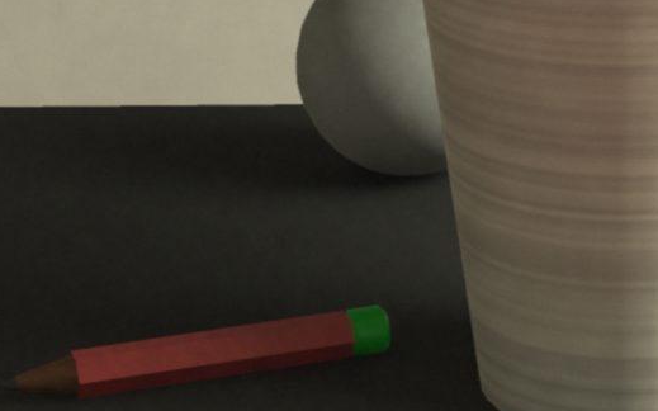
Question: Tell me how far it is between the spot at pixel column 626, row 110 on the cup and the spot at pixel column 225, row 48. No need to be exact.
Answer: 77 cm

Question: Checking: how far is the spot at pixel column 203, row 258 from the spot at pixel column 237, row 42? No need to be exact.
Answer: 63 cm

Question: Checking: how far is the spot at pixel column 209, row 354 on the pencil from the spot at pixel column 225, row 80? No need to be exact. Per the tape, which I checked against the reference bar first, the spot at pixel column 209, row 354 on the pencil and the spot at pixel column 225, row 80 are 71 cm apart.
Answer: 71 cm

